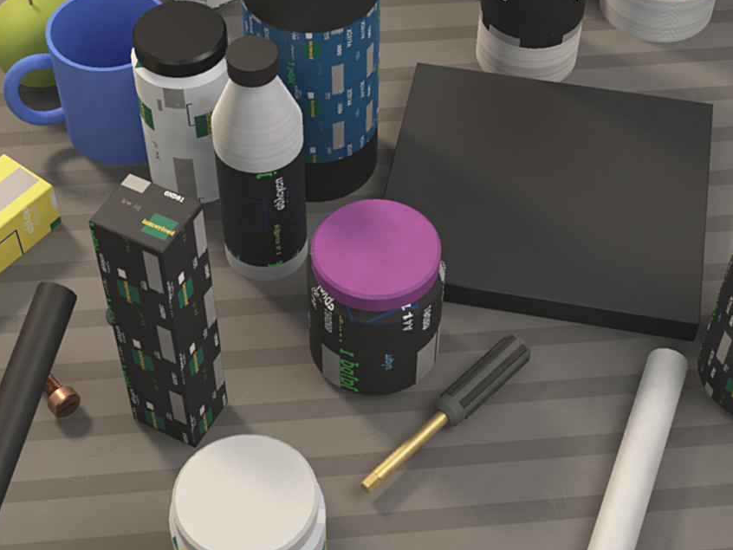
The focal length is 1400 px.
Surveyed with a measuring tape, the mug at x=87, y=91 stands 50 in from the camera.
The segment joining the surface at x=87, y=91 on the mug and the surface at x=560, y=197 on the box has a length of 17.4 in.
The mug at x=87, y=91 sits 50 in from the camera.
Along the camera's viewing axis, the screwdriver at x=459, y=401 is 45.2 in out.
